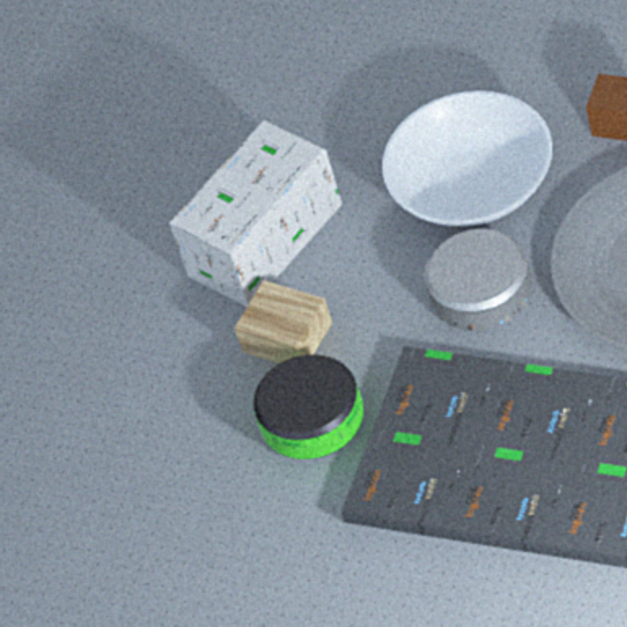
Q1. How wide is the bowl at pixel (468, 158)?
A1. 0.14 m

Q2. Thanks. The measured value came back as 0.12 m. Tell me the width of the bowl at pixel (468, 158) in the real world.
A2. 0.12 m

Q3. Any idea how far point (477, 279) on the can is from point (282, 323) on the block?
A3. 0.14 m

